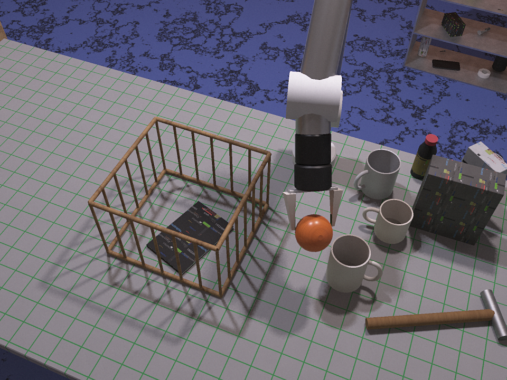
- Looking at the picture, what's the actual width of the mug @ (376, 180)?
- about 8.6 centimetres
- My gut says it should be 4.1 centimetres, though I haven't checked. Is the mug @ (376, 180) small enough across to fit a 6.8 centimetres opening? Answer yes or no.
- no
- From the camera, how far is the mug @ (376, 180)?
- about 134.7 centimetres
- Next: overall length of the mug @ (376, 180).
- about 13 centimetres
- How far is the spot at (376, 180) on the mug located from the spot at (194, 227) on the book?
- about 47.3 centimetres
